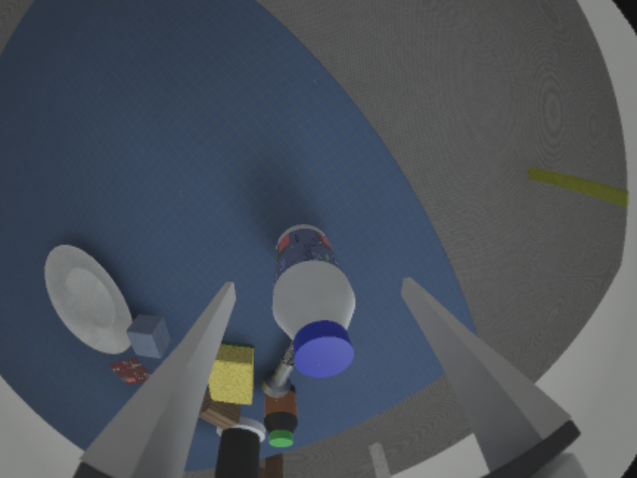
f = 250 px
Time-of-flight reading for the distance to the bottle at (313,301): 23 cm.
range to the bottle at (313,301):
23 cm
